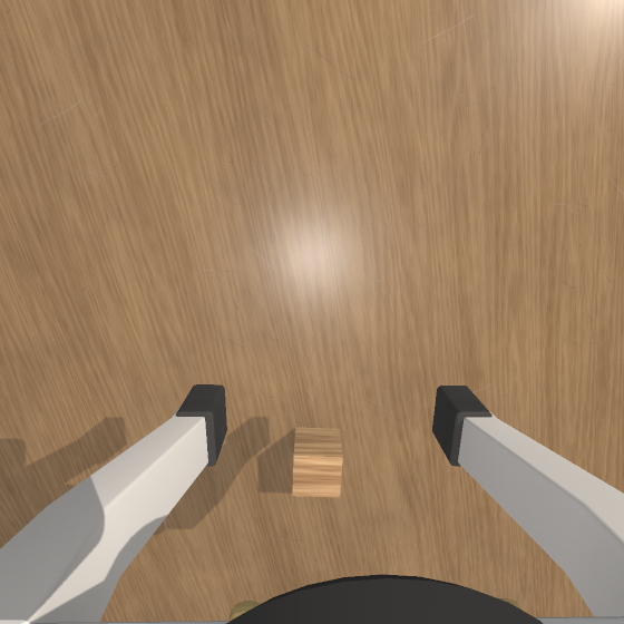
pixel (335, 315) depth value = 22 cm
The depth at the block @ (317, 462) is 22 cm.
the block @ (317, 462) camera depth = 22 cm
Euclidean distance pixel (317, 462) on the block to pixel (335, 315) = 9 cm
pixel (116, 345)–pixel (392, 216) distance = 18 cm
